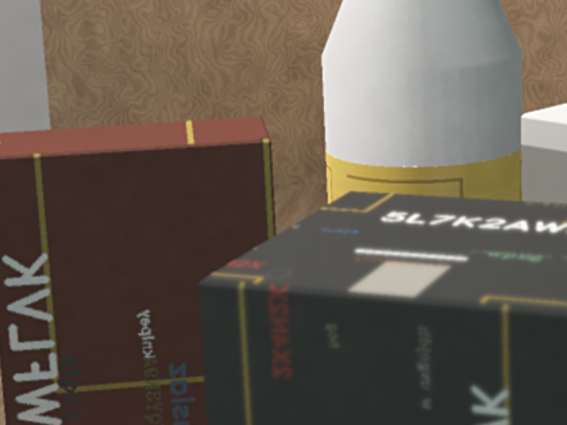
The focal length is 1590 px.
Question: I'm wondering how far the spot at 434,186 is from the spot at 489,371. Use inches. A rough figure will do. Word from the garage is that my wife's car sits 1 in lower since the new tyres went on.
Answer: Roughly 13 in.

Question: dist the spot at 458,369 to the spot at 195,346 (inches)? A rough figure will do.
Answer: Estimated: 10 in.

